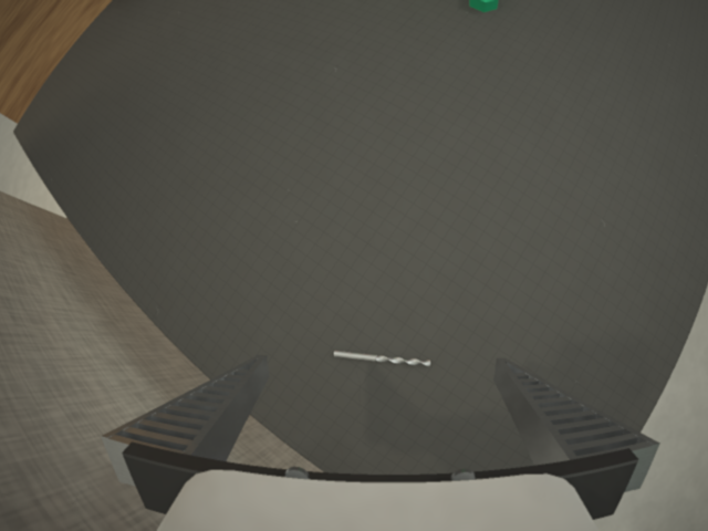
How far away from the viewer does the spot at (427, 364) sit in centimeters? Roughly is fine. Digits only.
23

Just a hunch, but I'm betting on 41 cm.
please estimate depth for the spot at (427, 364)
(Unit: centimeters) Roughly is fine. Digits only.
23

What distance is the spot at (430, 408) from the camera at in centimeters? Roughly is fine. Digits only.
23

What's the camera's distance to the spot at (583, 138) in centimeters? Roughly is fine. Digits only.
24

